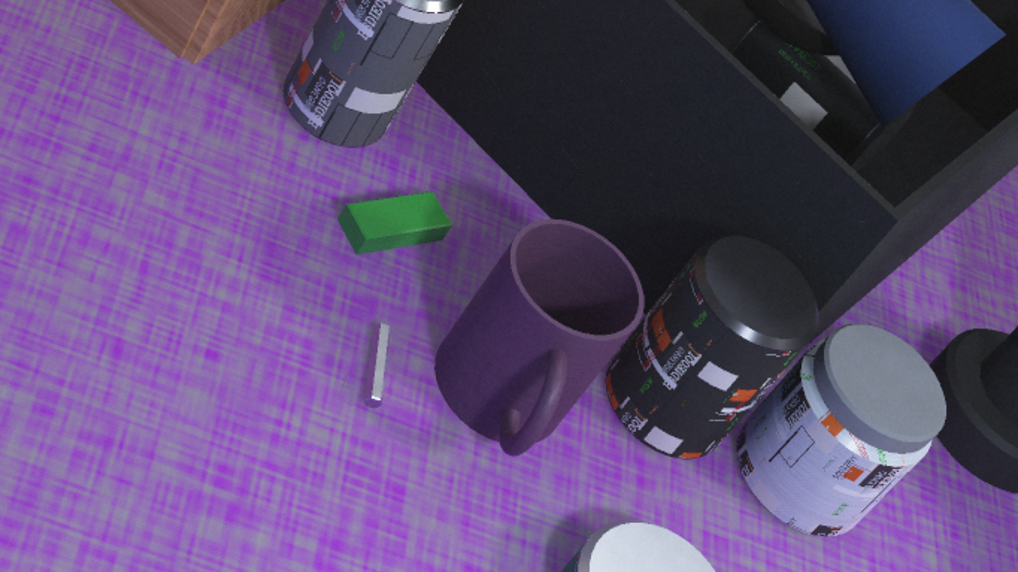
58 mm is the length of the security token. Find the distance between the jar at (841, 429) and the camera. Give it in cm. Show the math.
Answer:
Physical size ≈ 11.6 cm
Opposite edges: (763, 505), (915, 353)
Size in pixels = sqrt((915 - 763)^2 + (505 - 353)^2) = 215 px
Focal length ≈ 2010 px
Distance = focal length * physical size / size in pixels = 2010 * 11.6 / 215 = 108.4 cm
